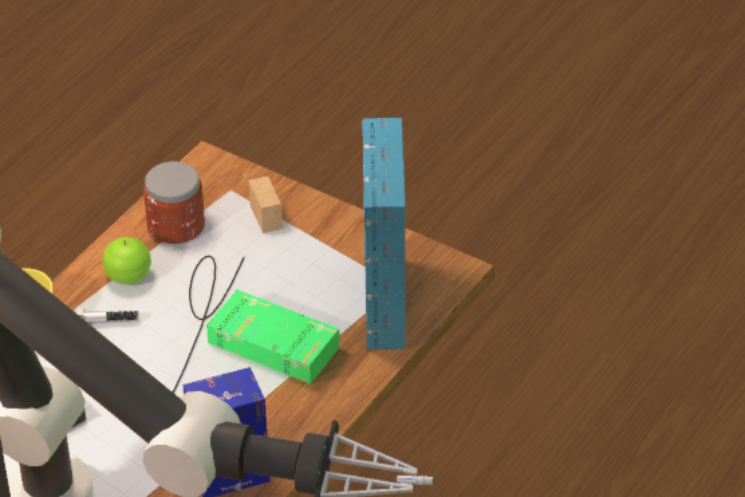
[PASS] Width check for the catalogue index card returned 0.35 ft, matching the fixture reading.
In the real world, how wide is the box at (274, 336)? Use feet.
0.3 ft
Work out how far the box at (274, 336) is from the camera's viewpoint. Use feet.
Close to 11.4 ft.
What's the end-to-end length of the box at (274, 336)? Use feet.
I'd say 0.6 ft.
